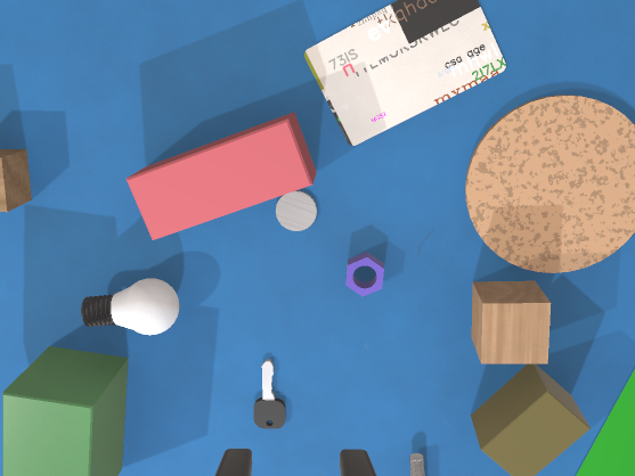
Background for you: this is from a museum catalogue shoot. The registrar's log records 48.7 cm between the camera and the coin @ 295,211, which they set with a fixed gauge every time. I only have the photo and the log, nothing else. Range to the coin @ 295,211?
48.7 cm
